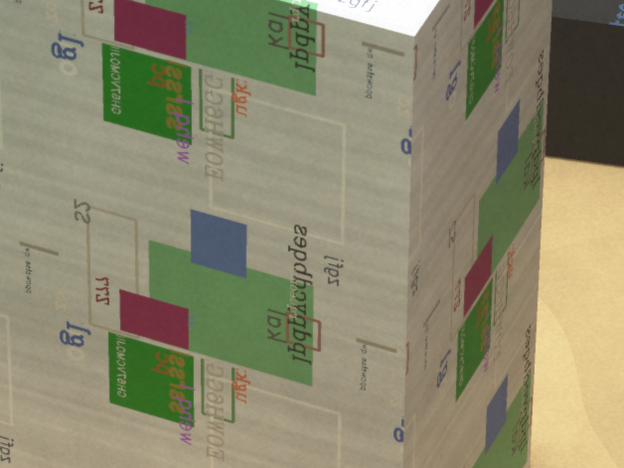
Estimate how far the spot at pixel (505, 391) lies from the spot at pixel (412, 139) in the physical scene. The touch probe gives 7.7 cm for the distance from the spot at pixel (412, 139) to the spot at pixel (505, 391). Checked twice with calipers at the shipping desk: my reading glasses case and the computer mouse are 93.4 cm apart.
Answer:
7.7 cm.
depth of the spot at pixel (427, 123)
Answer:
62.1 cm.
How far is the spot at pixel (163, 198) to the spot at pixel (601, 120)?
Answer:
13.6 cm.
